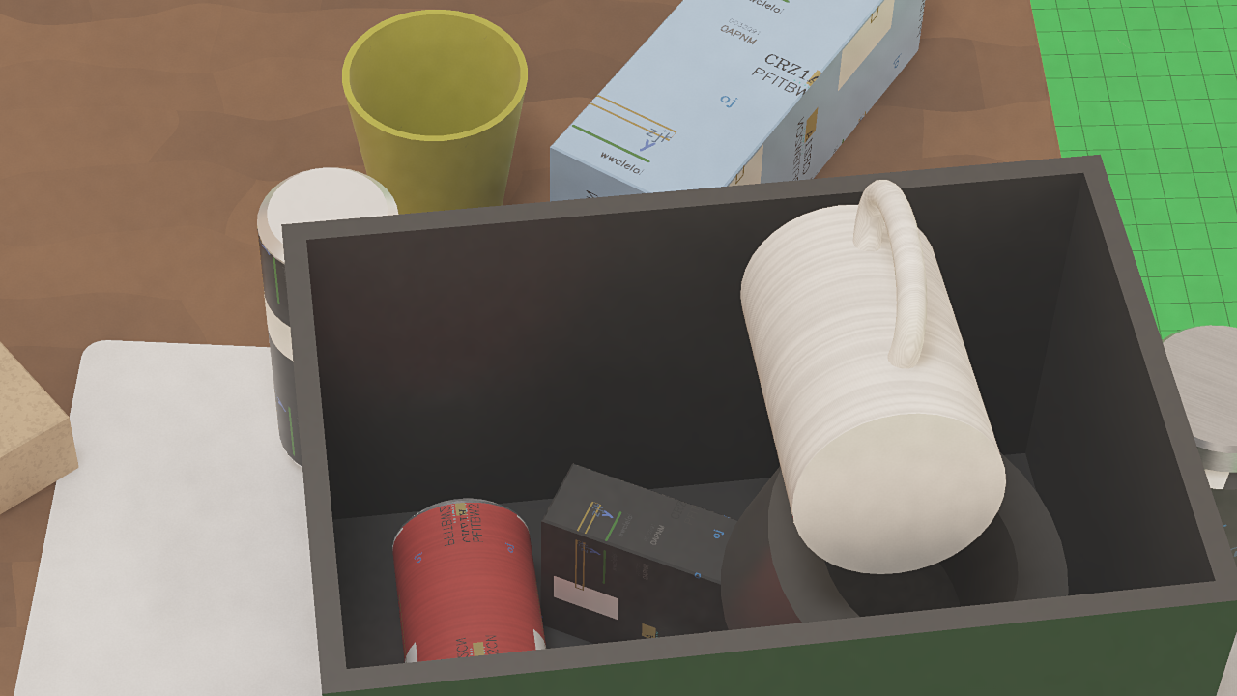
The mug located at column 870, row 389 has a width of 7 cm.
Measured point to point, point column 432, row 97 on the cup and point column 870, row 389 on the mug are 37 cm apart.
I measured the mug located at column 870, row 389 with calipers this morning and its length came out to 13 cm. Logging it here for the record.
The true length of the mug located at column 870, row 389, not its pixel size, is 13 cm.
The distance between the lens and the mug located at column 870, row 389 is 95 cm.
